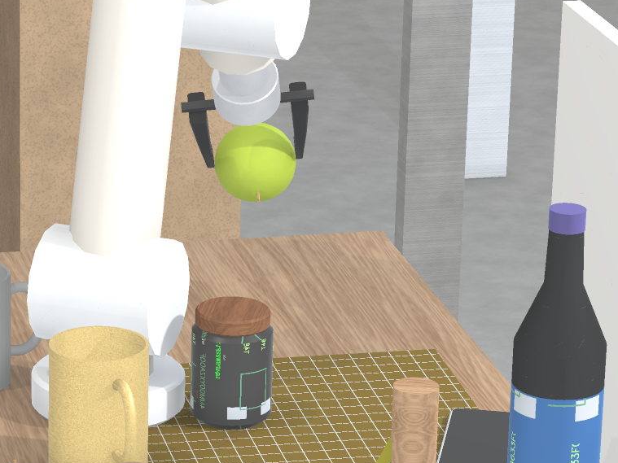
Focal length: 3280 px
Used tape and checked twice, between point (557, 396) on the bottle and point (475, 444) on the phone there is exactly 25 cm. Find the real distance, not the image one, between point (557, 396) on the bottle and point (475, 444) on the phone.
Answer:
25 cm
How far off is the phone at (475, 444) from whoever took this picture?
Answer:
About 257 cm
